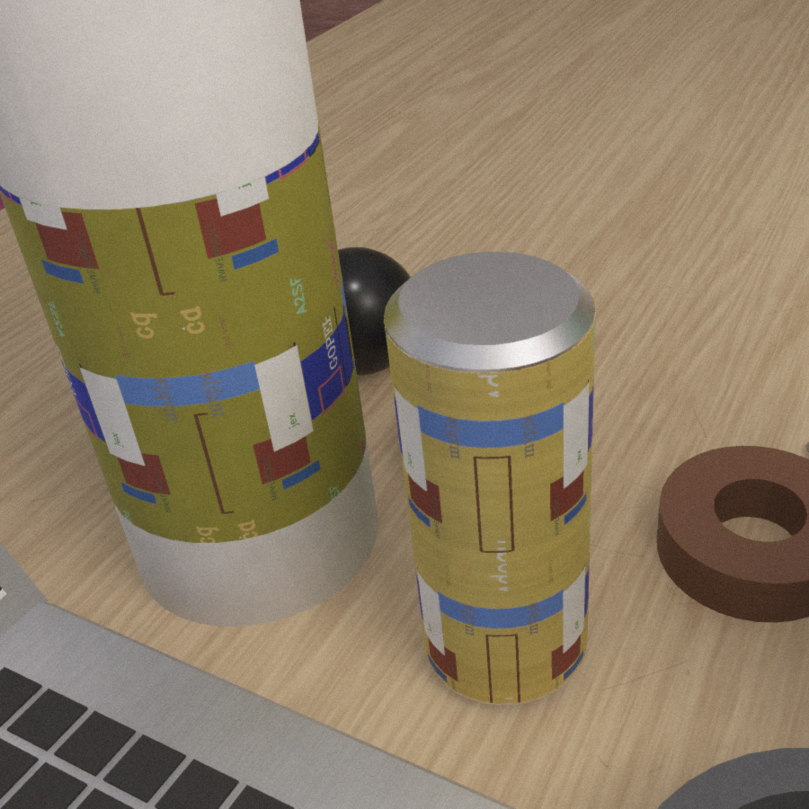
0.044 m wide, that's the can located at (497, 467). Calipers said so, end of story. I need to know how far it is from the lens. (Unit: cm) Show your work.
Physical size ≈ 4.4 cm (from the question)
Opposite edges: (406, 489), (590, 466)
Apparent size = √((590 - 406)² + (489 - 466)²) = 185 px
Focal length ≈ 1000 px
Distance = focal length · physical size / apparent size = 1000 · 4.4 / 185 = 23.8 cm
